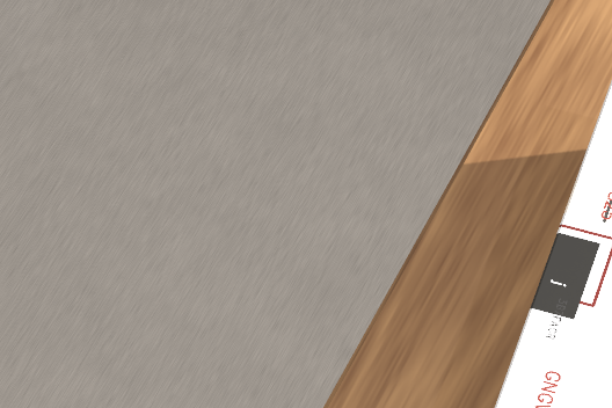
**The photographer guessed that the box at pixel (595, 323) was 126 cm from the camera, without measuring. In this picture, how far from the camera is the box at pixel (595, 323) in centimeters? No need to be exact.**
About 97 cm

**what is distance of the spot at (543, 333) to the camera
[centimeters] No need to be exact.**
About 97 cm

